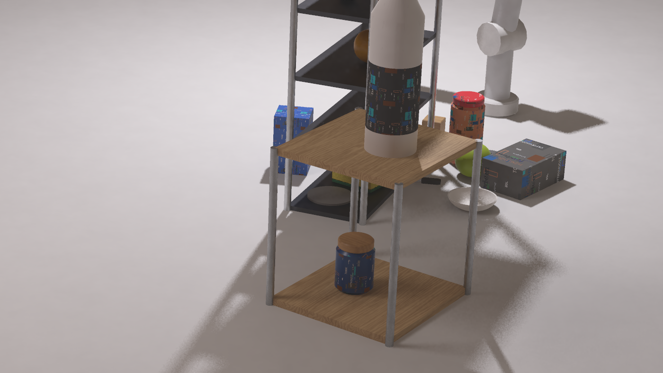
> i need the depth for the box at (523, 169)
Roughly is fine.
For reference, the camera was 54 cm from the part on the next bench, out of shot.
About 354 cm
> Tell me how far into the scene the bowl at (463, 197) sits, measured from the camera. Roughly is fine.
About 354 cm
